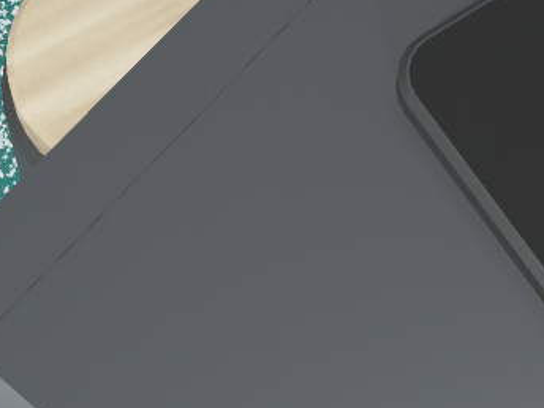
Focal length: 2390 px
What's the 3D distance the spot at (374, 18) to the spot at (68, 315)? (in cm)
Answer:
8.2cm.
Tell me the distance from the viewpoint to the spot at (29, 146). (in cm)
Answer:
62.3cm.
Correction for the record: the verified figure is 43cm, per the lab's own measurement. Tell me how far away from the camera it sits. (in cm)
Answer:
43cm.
